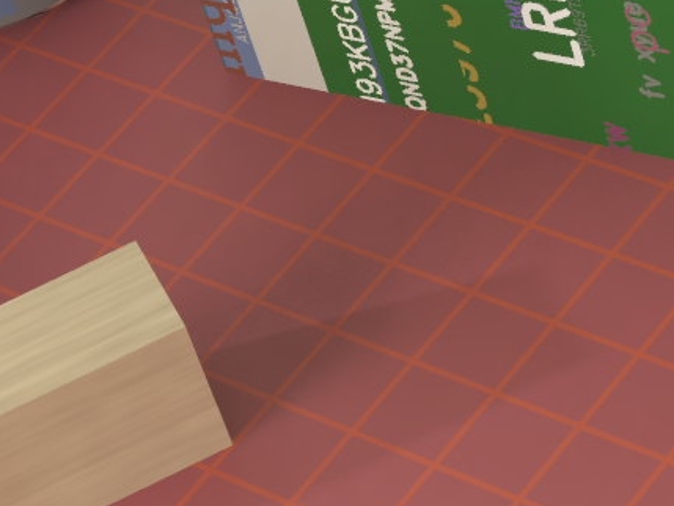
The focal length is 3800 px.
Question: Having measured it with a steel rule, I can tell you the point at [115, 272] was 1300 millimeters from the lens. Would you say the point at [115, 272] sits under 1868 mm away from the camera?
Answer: Yes.

